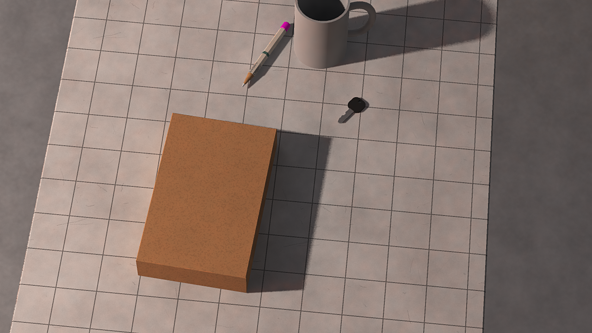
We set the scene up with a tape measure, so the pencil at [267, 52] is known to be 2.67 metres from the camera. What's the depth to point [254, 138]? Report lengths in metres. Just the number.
2.54
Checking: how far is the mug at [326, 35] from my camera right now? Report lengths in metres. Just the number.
2.59
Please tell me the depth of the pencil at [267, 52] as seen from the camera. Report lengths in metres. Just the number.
2.67
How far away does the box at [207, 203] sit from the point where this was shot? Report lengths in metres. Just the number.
2.48
